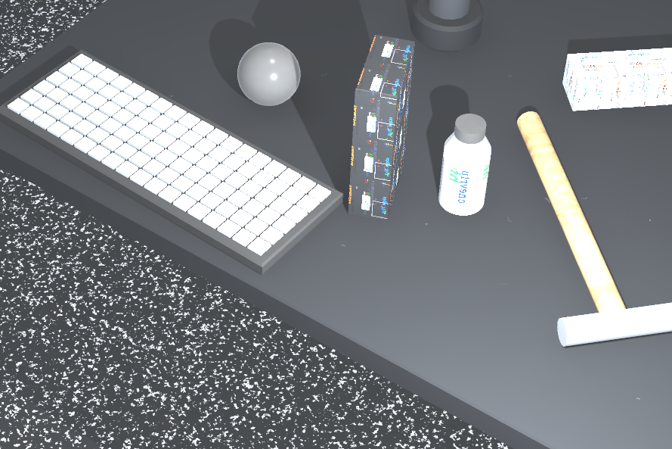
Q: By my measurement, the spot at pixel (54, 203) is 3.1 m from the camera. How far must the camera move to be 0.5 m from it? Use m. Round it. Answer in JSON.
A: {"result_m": 2.6}
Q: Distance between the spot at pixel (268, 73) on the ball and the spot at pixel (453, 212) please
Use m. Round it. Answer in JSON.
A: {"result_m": 0.3}
